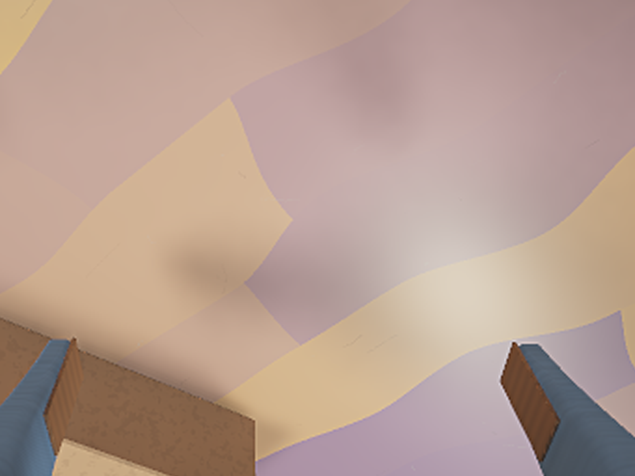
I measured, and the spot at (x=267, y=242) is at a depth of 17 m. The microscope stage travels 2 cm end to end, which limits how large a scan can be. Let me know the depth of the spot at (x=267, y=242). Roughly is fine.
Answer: It looks closer to 17 cm, so I'd double-check that 17 m.
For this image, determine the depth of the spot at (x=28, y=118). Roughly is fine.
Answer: approximately 13 cm
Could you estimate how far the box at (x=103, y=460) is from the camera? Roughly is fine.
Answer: approximately 17 cm
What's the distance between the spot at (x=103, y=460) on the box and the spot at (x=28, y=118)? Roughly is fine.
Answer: approximately 11 cm
